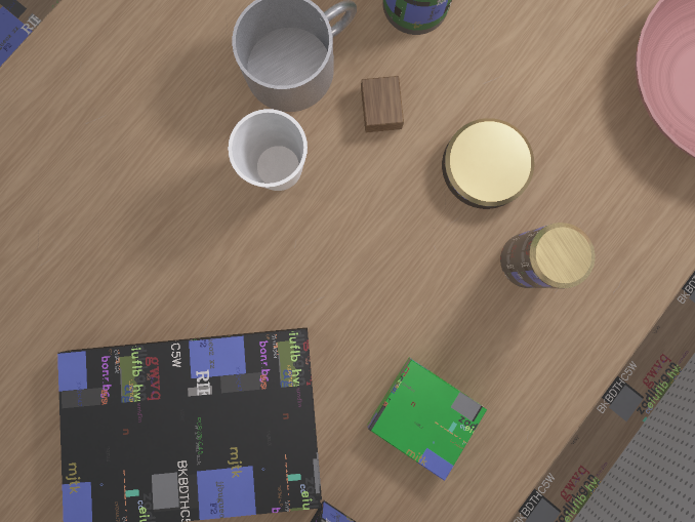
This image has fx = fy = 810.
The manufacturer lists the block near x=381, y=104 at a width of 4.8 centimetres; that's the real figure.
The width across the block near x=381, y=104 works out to 4.8 centimetres.
